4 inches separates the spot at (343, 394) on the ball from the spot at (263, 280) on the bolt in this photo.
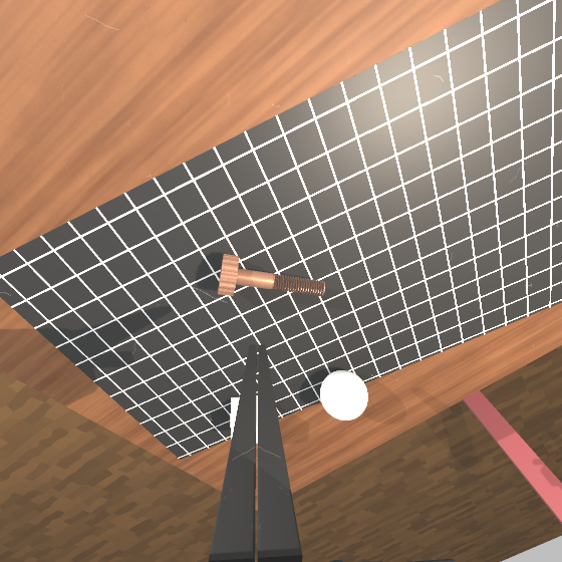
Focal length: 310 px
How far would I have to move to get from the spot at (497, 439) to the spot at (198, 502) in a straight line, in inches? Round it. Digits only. 57
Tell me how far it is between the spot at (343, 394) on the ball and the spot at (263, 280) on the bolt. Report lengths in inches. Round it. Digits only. 4
